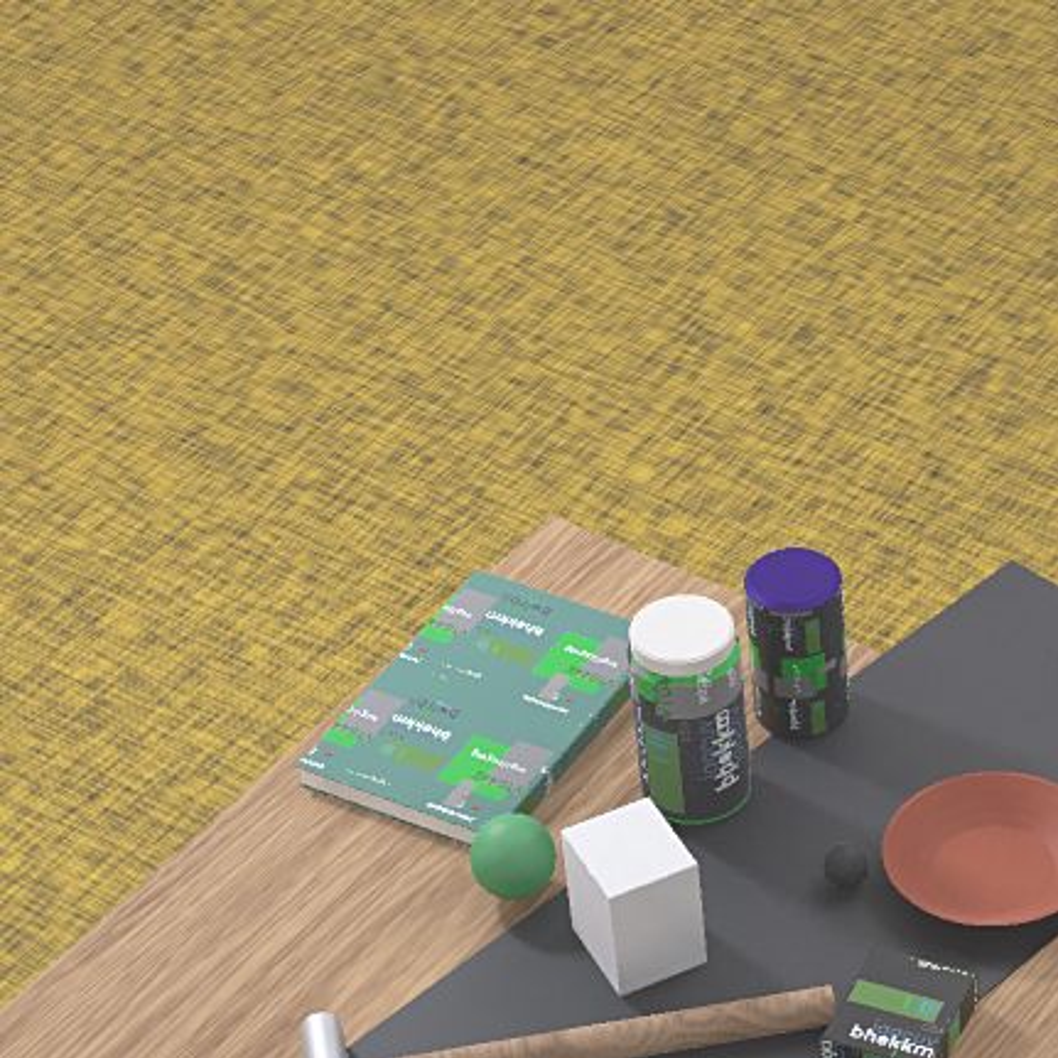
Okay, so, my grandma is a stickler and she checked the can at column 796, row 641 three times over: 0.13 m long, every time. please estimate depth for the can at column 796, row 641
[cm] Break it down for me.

Actual size = 13.0 cm (as stated)
Edge pixels: (791, 548), (802, 736)
Size in pixels = sqrt((802 - 791)**2 + (736 - 548)**2) = 188 px
Focal length ~ 4270 px
Distance from the camera = focal length * actual size / size in pixels = 4270 * 13.0 / 188 = 295.3 cm
